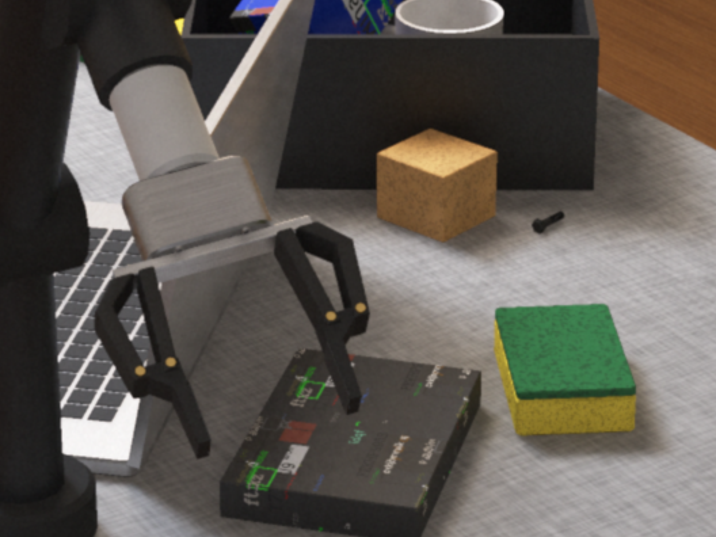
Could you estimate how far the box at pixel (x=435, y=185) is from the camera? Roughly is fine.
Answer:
Maybe 2 m.
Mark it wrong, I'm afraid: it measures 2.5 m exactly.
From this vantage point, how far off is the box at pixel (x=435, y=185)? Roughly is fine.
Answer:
2.5 m.
